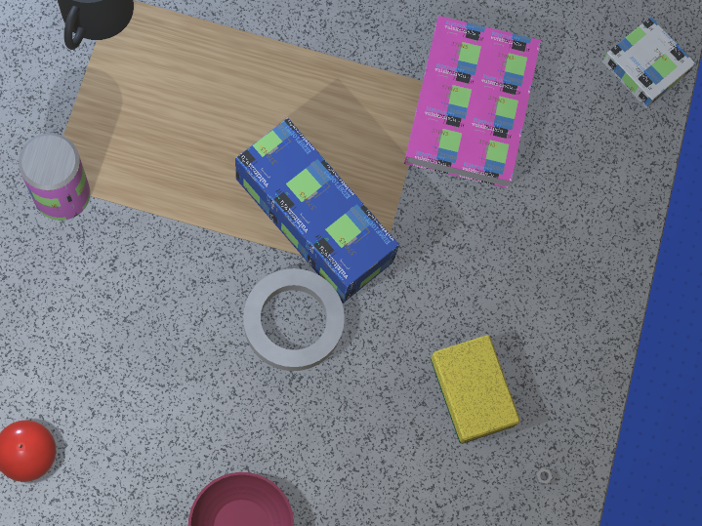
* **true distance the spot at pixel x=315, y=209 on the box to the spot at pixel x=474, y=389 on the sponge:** 0.9 feet
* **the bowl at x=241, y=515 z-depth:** 5.4 feet
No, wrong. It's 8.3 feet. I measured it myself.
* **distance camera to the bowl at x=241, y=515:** 8.3 feet
